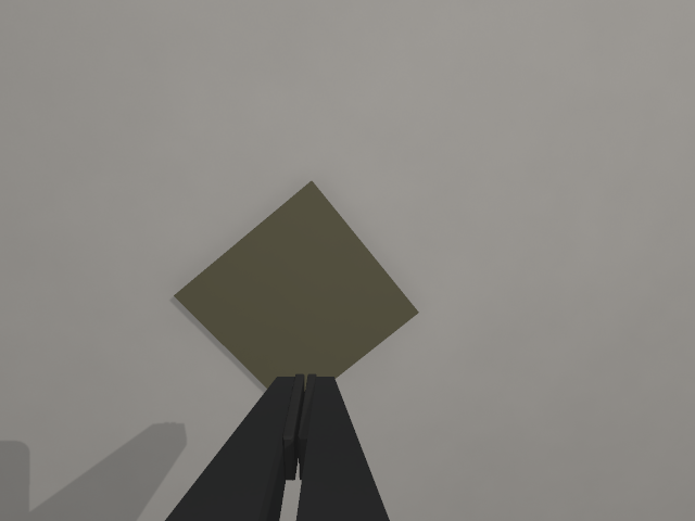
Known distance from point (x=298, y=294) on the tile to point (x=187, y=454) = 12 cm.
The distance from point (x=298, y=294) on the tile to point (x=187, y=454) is 12 cm.
